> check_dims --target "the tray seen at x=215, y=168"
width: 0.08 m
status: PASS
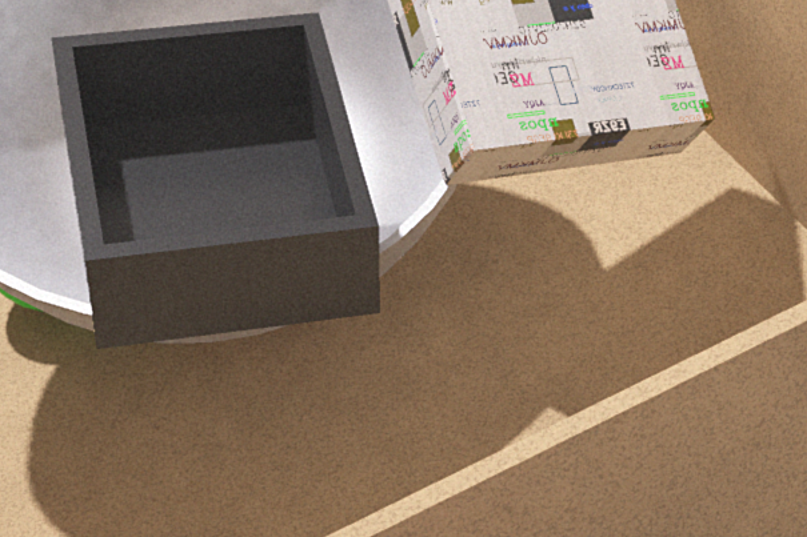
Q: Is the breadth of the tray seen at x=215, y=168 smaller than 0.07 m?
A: Nope
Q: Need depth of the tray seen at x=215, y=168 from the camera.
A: 0.69 m
